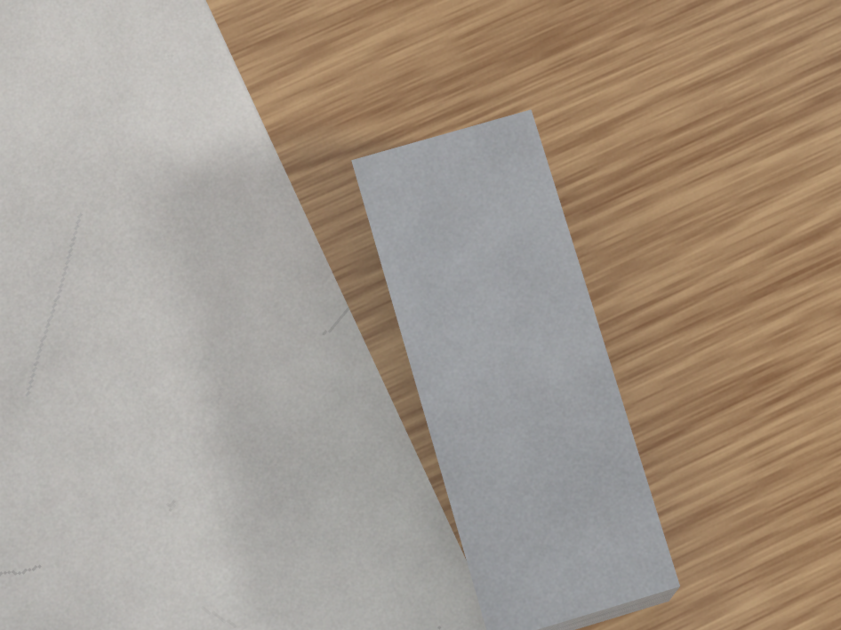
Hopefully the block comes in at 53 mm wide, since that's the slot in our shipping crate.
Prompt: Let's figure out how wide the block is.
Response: 38 mm

